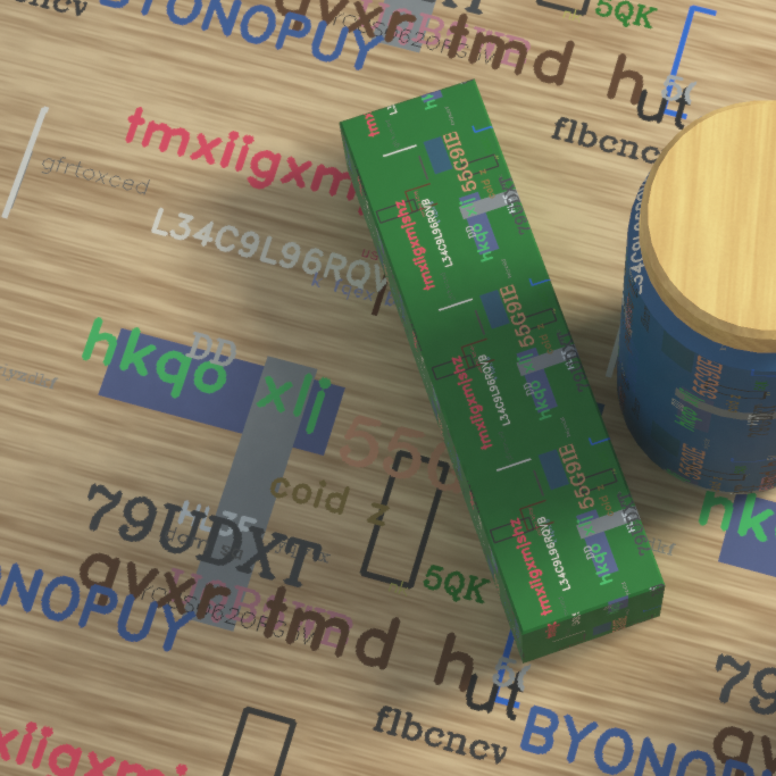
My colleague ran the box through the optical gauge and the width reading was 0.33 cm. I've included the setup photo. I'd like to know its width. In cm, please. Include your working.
0.33 cm can't be right, so I'll go by the picture.
Distance ≈ 82.5 cm
Edges: (427, 394), (573, 342)
Span in pixels = sqrt((573 - 427)^2 + (394 - 342)^2) = 155 px
Focal length ≈ 2660 px
True span = distance * span in pixels / focal length = 82.5 * 155 / 2660 = 4.8 cm
